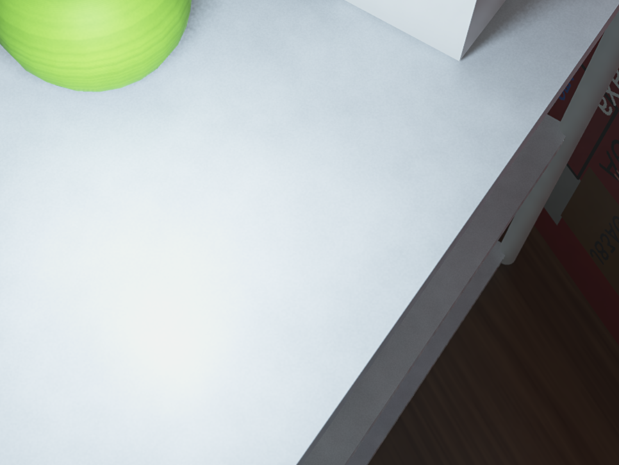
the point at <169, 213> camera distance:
0.311 m
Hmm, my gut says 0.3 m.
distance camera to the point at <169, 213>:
0.311 m
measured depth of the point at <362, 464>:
0.604 m
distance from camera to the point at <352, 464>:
0.604 m
